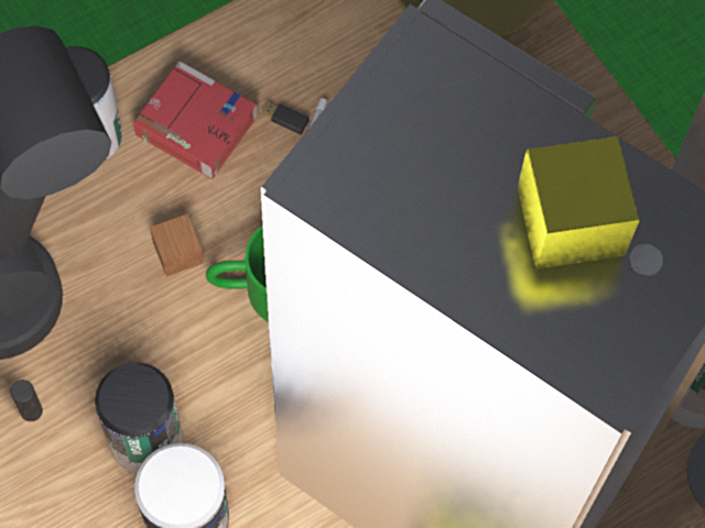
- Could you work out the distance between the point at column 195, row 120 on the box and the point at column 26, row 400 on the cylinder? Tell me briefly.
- About 32.1 centimeters.
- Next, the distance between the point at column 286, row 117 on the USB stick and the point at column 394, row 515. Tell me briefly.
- ~44.8 centimeters
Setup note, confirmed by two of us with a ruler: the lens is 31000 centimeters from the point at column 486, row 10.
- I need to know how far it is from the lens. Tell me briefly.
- About 181.6 centimeters, going by the photo. Is 31000 centimeters a typo?
